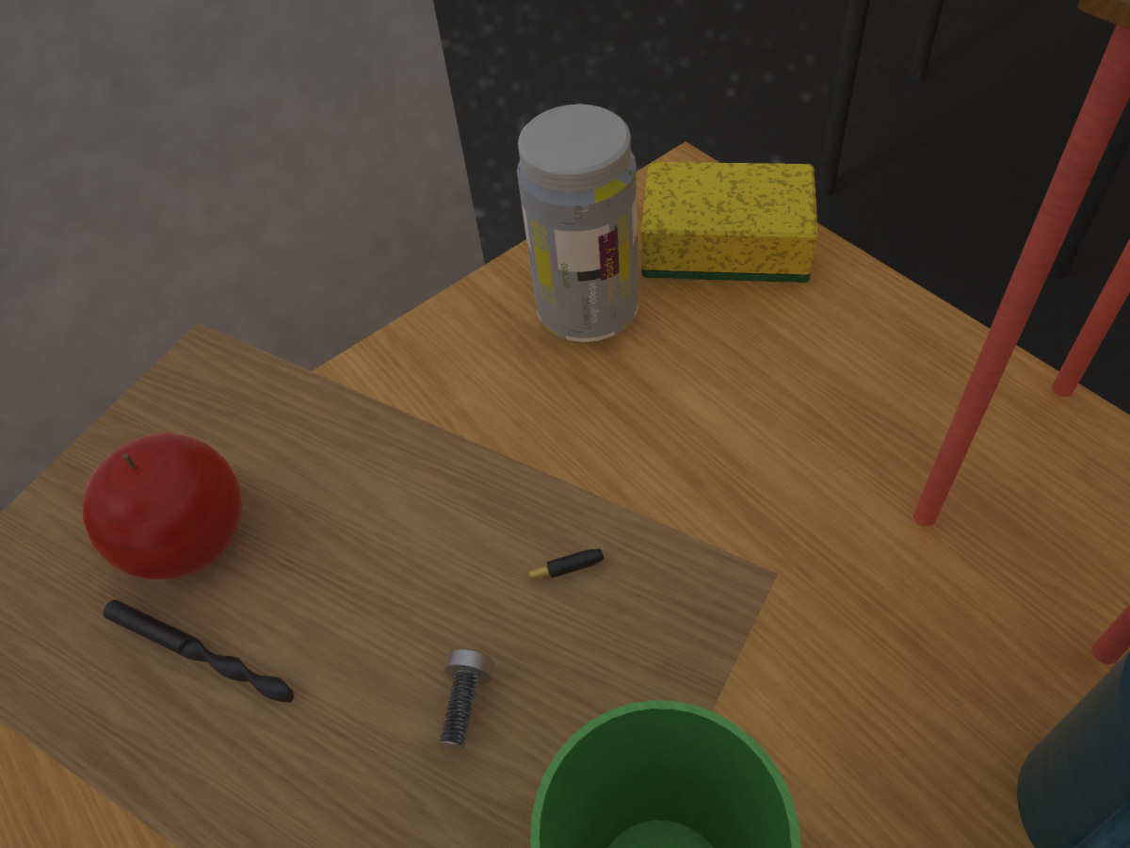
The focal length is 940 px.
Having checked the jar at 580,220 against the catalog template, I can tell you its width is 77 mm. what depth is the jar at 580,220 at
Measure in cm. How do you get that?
Actual size = 7.7 cm (from the question)
Edges: (525, 224), (637, 222)
Apparent size = sqrt((637 - 525)^2 + (224 - 222)^2) = 112 px
Depth = focal length * actual size / apparent size = 940 * 7.7 / 112 = 64.6 cm
